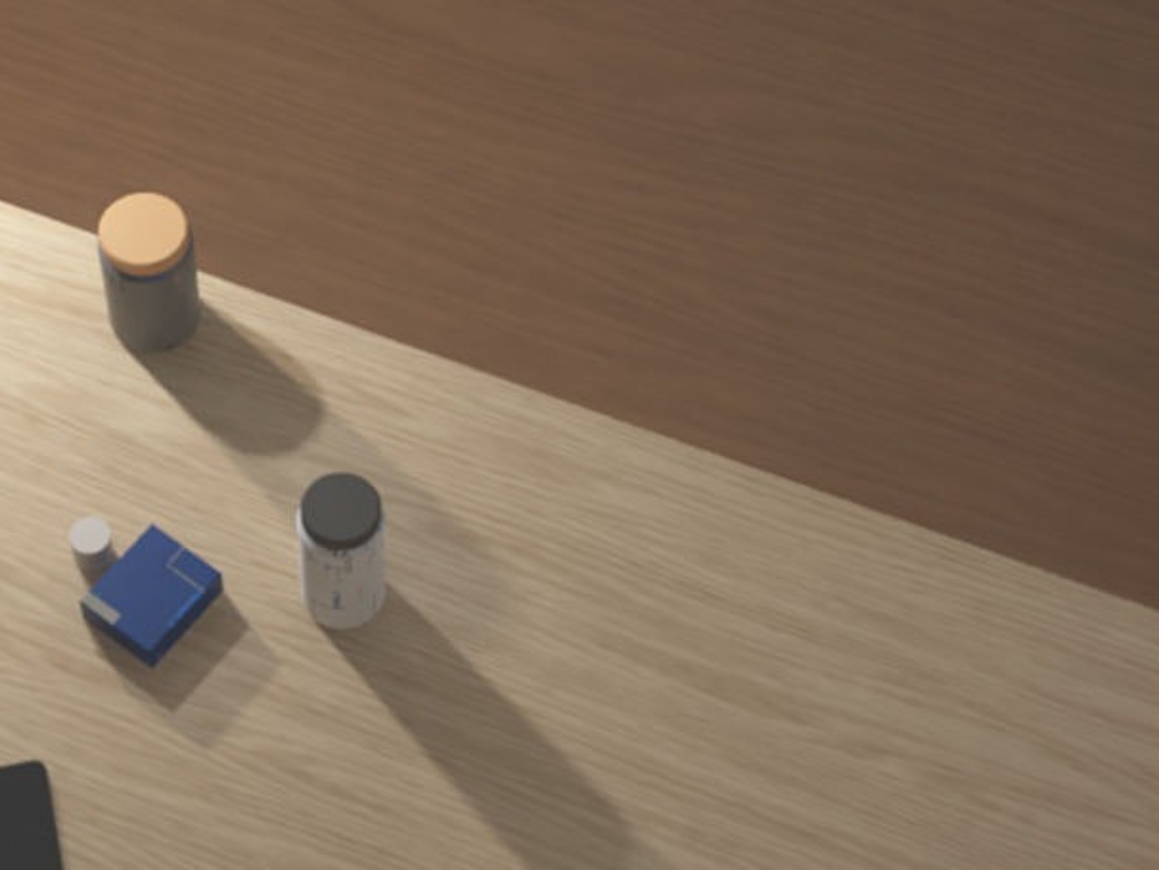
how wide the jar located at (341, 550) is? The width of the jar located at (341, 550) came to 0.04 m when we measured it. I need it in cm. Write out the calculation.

Actual size ≈ 4.0 cm (given)
So the width is 4.0 cm.
